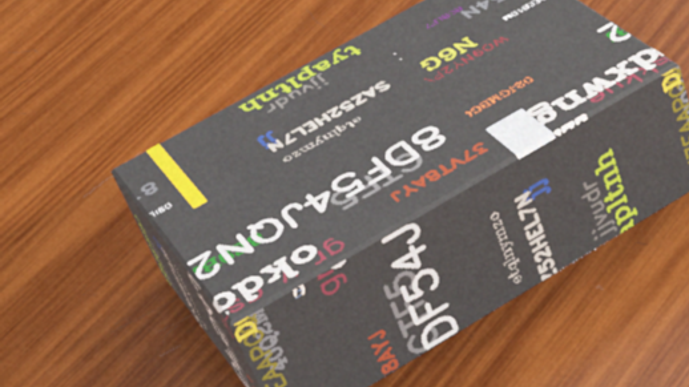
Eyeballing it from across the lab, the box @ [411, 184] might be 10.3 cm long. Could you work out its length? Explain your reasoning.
Depth ≈ 38.1 cm
Edges: (188, 309), (636, 37)
Size in pixels = √((636 − 188)² + (309 − 37)²) = 524 px
Focal length ≈ 1830 px
Actual size = depth × size in pixels ÷ focal length = 38.1 × 524 ÷ 1830 = 10.9 cm
